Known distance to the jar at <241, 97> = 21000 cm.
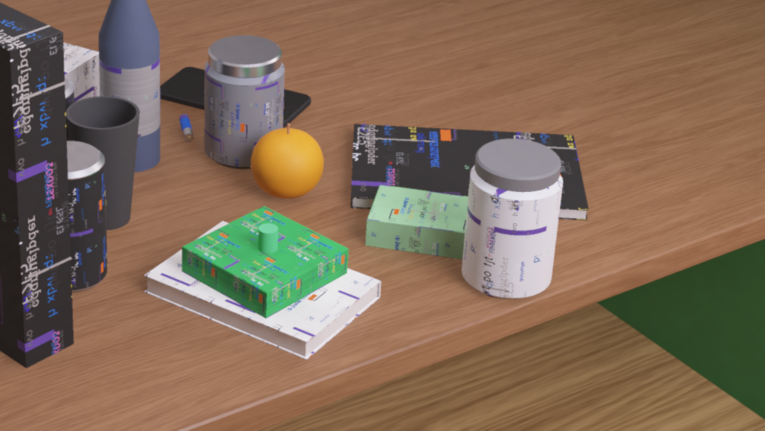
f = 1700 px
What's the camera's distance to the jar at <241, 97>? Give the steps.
21000 cm can't be right, so I'll go by the picture.
True size ≈ 7.9 cm
Endpoints: (204, 101), (283, 101)
Apparent size = 283 − 204 = 79 px
Distance from the camera = focal length × true size ÷ apparent size = 1700 × 7.9 ÷ 79 = 170.0 cm
